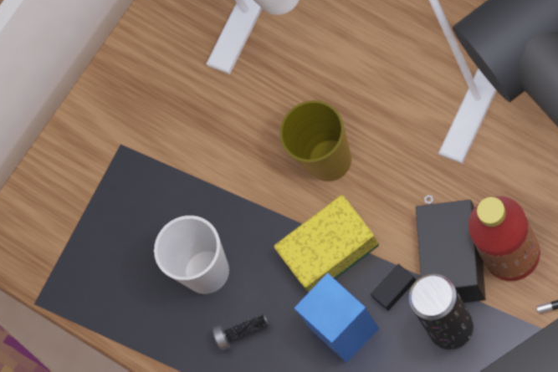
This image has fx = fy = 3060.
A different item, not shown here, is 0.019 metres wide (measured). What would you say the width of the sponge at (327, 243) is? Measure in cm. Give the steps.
Distance: about 354.3 cm
Opposite edges: (292, 271), (361, 219)
Span in pixels = sqrt((361 - 292)^2 + (271 - 219)^2) = 86 px
True span = distance * span in pixels / focal length = 354.3 * 86 / 3060 = 10.0 cm
